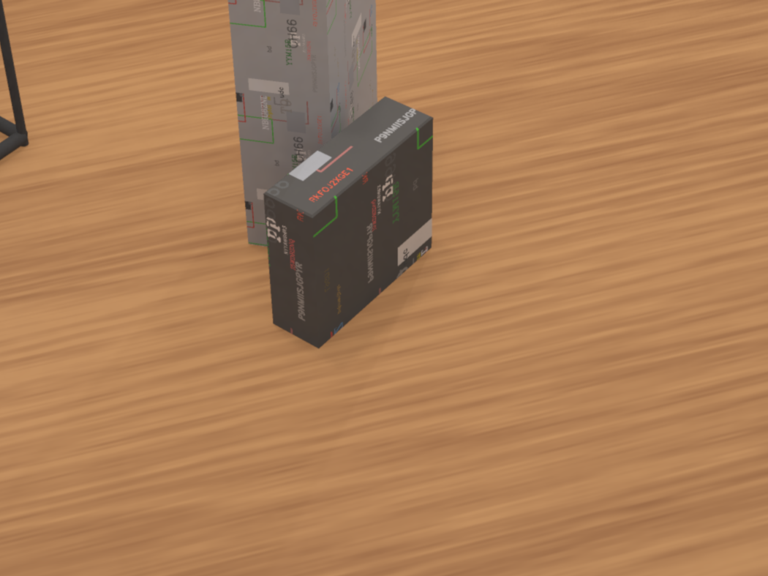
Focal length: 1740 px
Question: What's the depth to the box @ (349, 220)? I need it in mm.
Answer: 741 mm

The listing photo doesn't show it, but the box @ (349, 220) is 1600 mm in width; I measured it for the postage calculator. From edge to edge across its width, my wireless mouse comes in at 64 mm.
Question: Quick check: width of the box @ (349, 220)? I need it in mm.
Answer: That 1600 mm doesn't fit this picture. I'd estimate 96 mm.

